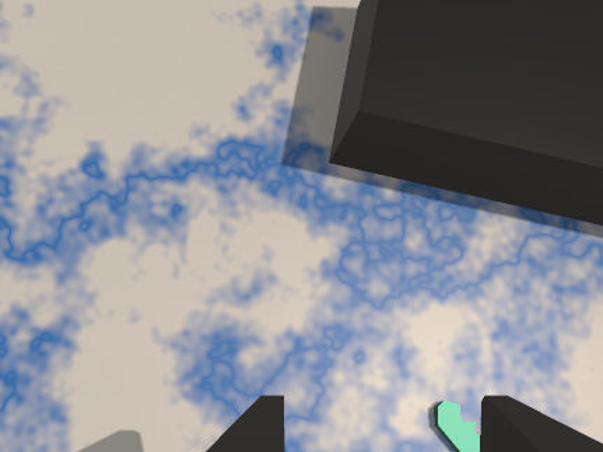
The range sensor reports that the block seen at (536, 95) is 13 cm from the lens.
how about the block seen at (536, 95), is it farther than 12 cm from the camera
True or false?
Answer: true
